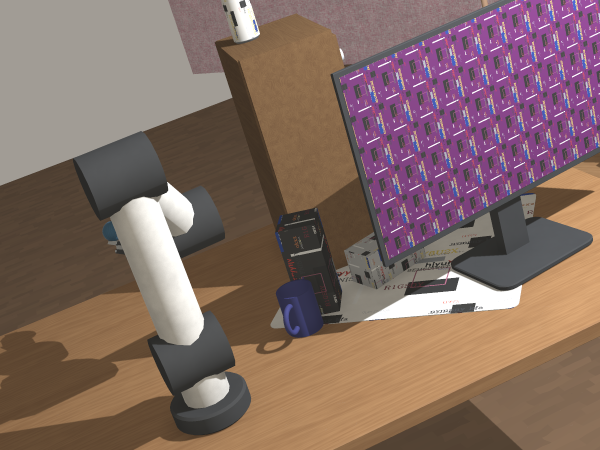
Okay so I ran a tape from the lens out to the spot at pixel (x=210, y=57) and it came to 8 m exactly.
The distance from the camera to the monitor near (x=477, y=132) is 1.78 m.
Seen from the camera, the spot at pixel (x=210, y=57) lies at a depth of 8 m.
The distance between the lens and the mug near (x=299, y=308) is 1.84 m.
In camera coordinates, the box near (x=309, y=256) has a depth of 1.87 m.
